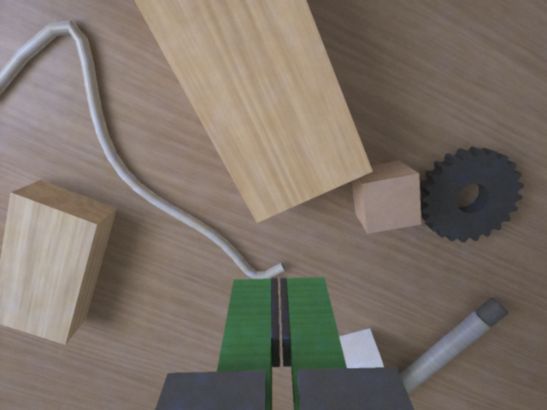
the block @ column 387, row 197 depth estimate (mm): 152
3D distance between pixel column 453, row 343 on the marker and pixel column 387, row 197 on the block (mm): 119
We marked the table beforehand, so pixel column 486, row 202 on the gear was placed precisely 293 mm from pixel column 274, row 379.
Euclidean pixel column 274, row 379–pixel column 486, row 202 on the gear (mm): 293
